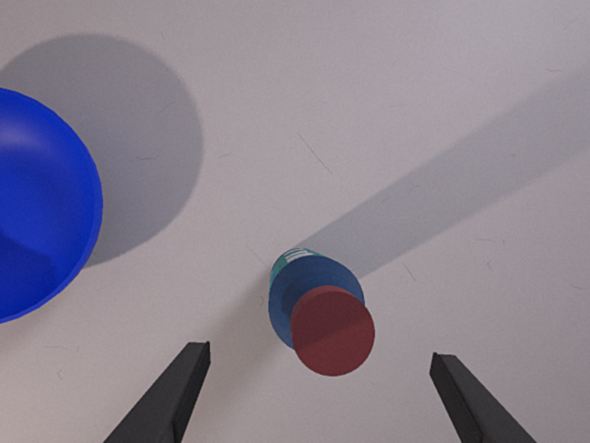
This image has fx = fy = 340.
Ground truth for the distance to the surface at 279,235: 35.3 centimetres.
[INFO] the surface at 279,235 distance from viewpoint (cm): 35.3
